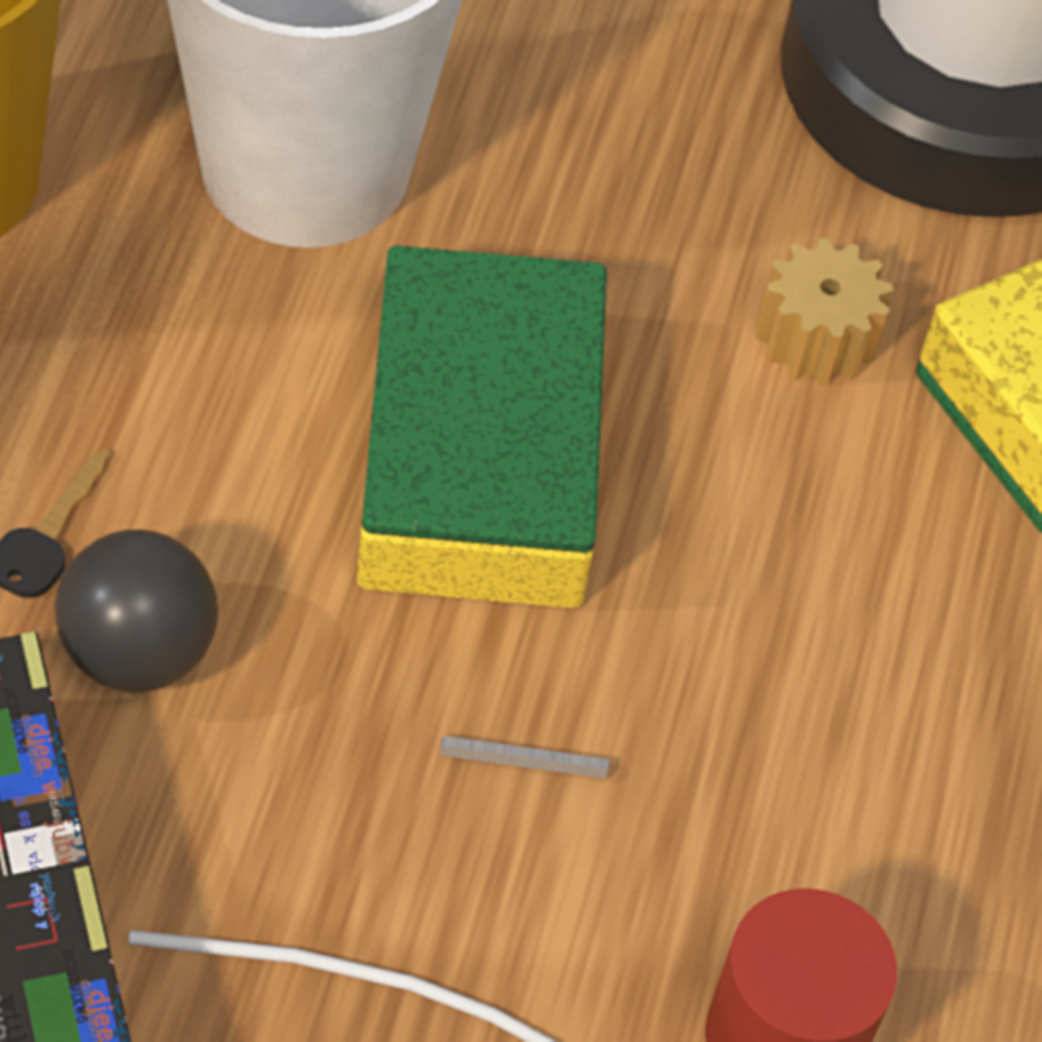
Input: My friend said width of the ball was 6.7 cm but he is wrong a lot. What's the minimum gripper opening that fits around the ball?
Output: roughly 4.2 cm
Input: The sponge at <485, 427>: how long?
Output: roughly 9.9 cm
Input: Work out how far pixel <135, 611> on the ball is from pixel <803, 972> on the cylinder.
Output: roughly 18.9 cm
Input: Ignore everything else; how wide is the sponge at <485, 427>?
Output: roughly 6.1 cm
